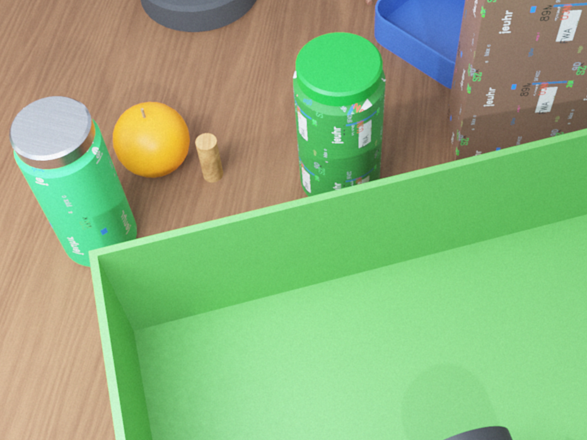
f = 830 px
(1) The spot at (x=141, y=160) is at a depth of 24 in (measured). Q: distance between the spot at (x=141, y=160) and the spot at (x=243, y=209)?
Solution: I get 3.3 in.
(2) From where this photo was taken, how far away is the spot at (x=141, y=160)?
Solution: The depth is 24 in.
